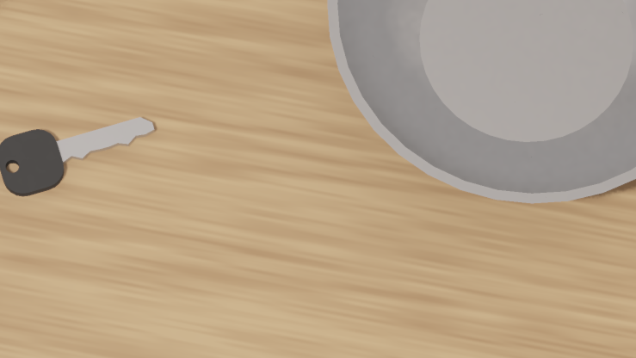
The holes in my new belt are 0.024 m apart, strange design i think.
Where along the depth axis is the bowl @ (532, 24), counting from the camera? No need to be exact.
Approx. 1.3 m.

